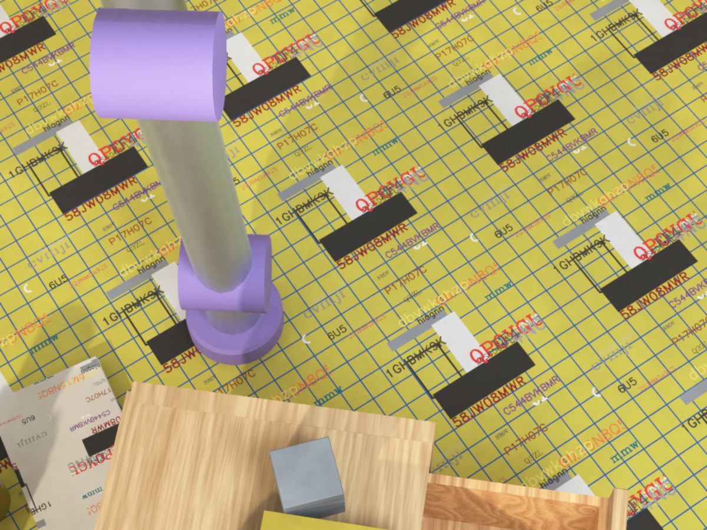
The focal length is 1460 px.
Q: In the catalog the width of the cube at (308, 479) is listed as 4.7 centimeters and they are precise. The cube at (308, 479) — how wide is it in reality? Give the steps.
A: Physical span: about 4.7 cm (as stated)
No estimate is needed, so the answer is 4.7 cm.
